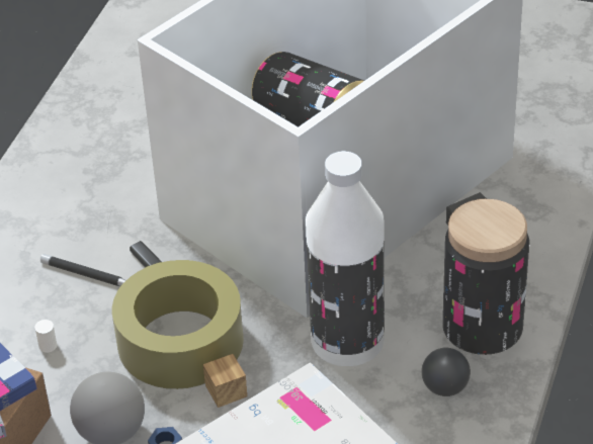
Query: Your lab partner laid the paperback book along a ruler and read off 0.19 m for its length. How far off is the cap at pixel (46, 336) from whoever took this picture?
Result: 1.58 m
